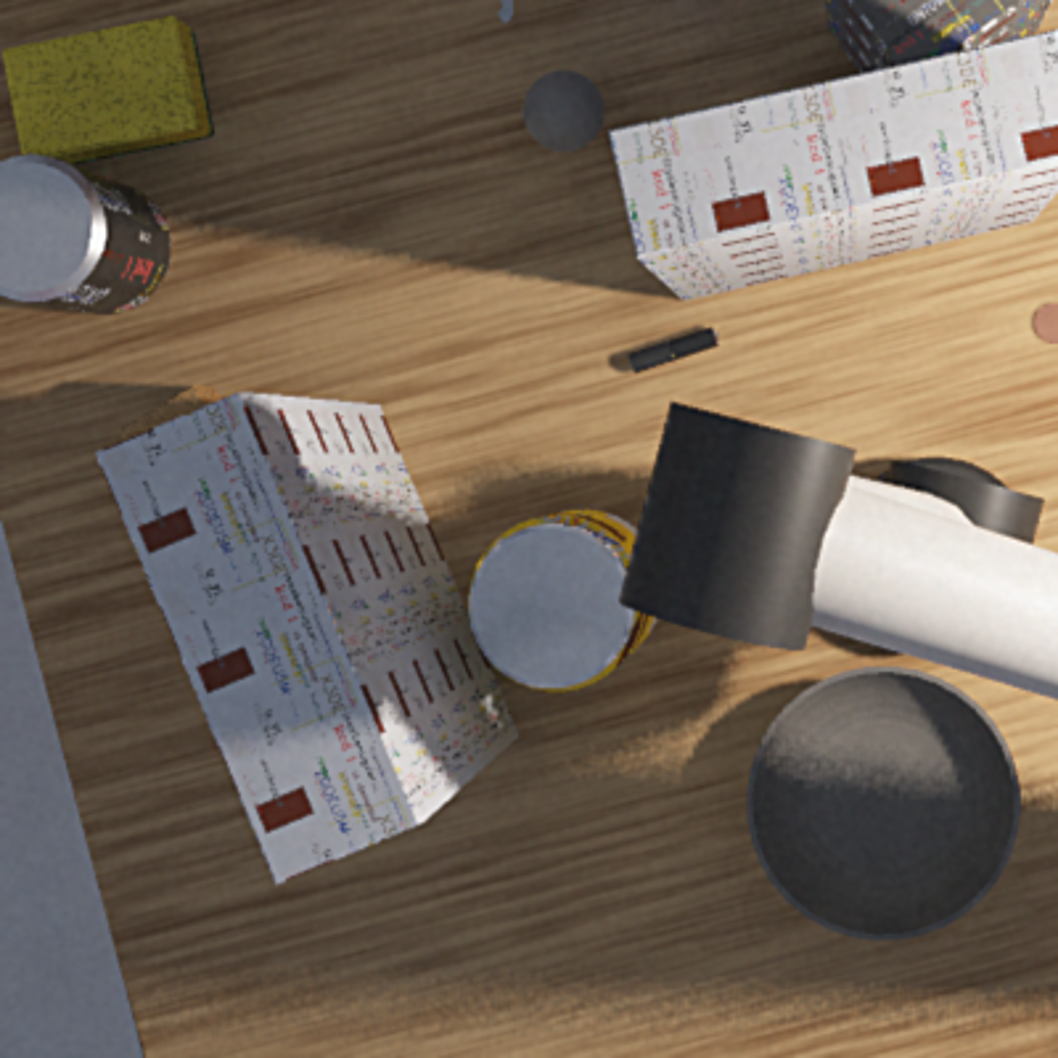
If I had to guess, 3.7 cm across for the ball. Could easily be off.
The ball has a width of 3.8 cm.
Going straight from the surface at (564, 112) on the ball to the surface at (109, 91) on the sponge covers 22 cm.
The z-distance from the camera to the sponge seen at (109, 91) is 123.7 cm.
